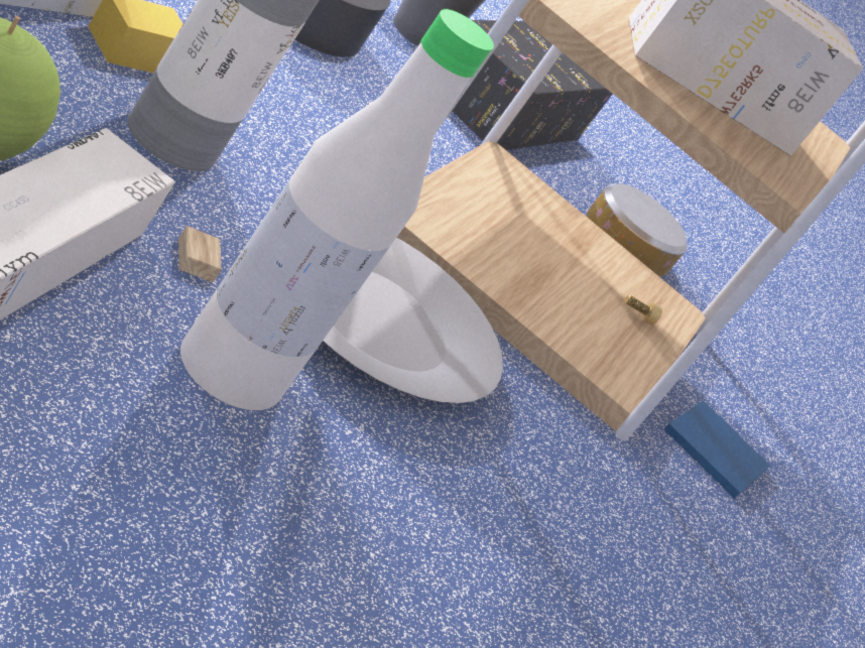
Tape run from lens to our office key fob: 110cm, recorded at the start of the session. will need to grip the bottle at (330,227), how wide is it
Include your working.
Depth ≈ 73.3 cm
Edge pixels: (293, 175), (393, 242)
Size in pixels = √((393 − 293)² + (242 − 175)²) = 120 px
Focal length ≈ 1490 px
True size = depth × size in pixels ÷ focal length = 73.3 × 120 ÷ 1490 = 5.9 cm
